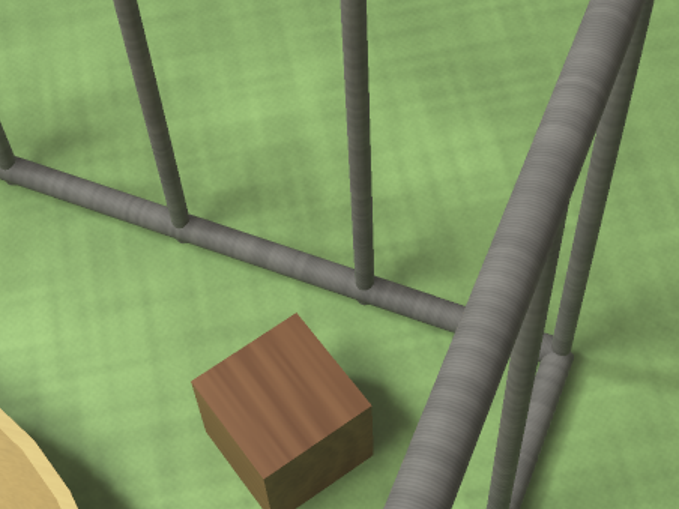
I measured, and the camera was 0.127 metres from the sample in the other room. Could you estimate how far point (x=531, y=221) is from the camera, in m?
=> I'd estimate 0.163 metres.
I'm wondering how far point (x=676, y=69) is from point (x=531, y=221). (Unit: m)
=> About 0.212 metres.
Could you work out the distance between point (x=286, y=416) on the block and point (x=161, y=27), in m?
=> Just about 0.13 metres.
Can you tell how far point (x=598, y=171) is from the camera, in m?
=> I'd say 0.252 metres.
